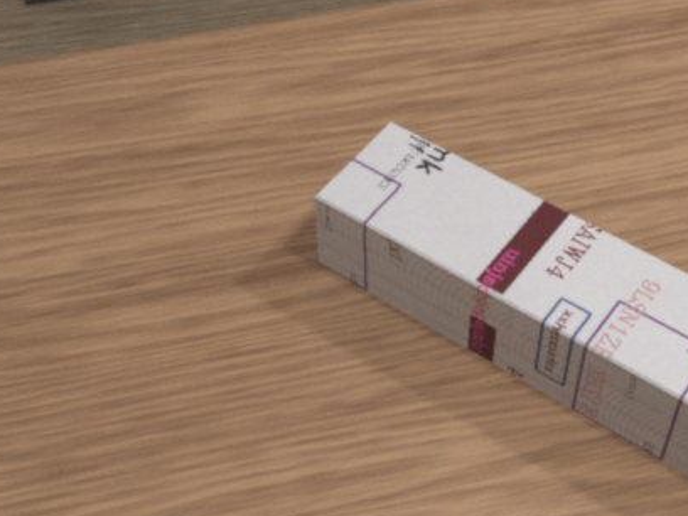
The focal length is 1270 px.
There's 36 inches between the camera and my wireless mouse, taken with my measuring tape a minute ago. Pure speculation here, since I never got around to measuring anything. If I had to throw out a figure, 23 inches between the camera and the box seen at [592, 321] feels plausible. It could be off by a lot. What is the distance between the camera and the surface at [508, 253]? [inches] The camera is 17.2 inches from the surface at [508, 253].
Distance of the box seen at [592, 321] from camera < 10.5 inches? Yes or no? no
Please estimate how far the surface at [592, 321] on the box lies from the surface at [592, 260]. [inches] About 1 inch.
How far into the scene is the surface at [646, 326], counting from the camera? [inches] It's 16.4 inches away.
